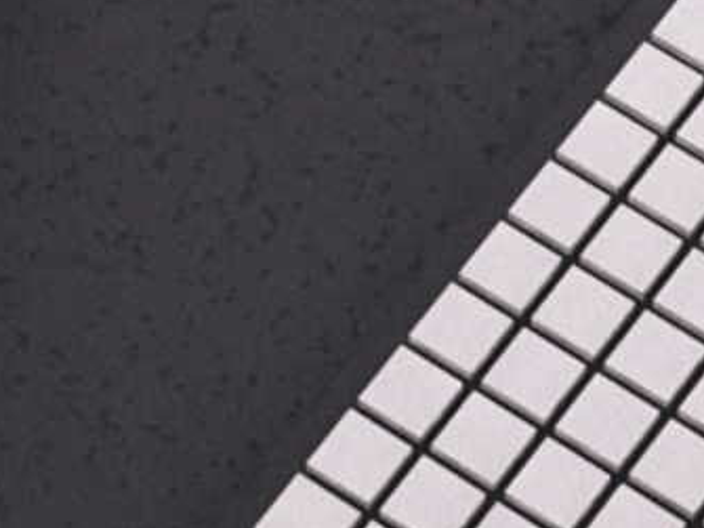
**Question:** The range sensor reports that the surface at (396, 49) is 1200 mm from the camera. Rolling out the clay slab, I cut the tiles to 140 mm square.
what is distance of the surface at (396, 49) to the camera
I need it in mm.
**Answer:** 1200

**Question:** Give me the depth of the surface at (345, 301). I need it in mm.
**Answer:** 1161

